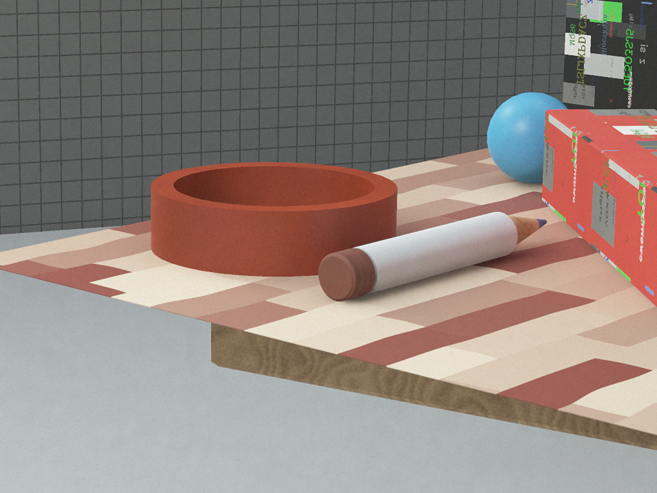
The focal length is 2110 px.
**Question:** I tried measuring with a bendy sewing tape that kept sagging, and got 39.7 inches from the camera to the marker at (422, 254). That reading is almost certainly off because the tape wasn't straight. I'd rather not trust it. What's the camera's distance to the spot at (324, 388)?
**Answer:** around 107.8 inches

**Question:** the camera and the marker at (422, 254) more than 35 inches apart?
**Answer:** no

